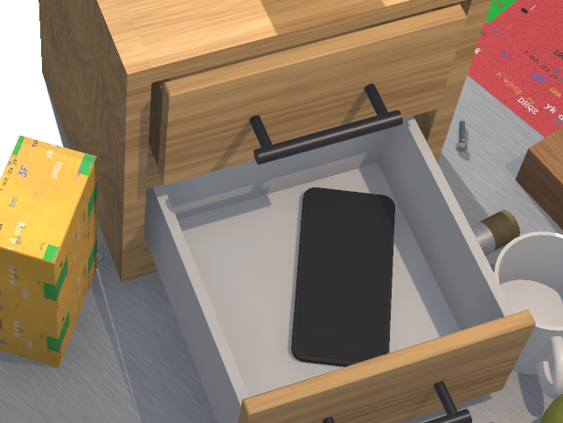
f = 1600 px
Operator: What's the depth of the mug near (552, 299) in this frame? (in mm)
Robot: 1292 mm
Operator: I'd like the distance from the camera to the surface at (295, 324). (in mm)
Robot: 1231 mm
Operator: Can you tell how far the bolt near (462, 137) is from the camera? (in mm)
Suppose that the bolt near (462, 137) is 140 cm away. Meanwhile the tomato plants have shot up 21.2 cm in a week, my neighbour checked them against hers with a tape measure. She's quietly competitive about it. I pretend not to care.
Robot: 1400 mm
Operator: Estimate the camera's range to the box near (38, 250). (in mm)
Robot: 1116 mm
